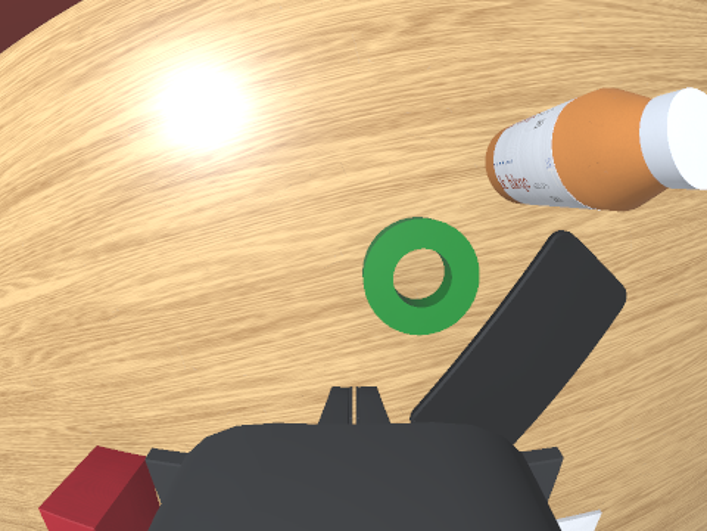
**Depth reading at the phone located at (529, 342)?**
Around 233 millimeters

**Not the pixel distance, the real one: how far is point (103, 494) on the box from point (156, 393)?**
Around 83 millimeters

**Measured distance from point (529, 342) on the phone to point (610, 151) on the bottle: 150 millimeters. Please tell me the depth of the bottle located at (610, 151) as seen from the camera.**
Around 110 millimeters

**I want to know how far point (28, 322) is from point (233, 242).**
Around 185 millimeters

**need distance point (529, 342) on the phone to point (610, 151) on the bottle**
150 millimeters

